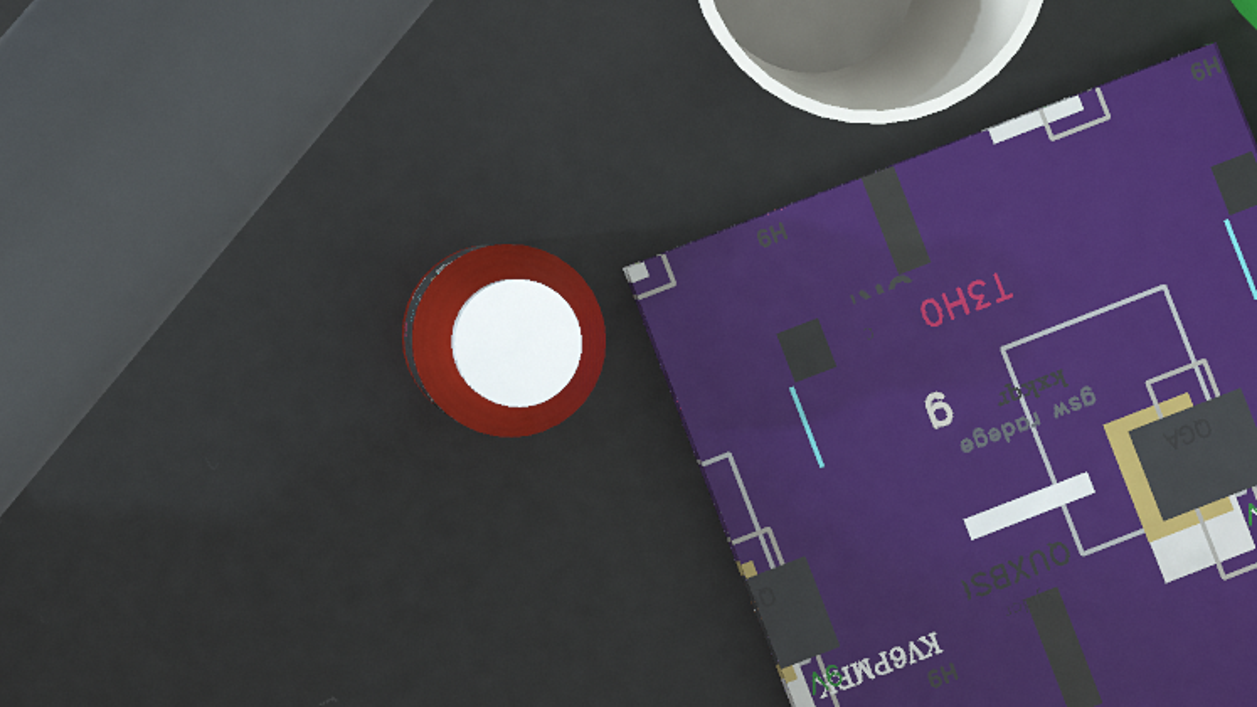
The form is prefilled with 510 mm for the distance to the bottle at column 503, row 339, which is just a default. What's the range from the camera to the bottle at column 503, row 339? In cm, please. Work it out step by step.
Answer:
Real size ~ 4.9 cm
Opposite edges: (403, 340), (604, 340)
Size in the image = 604 - 403 = 201 px
Focal length ~ 4570 px
Depth = focal length * real size / size in the image = 4570 * 4.9 / 201 = 111.4 cm
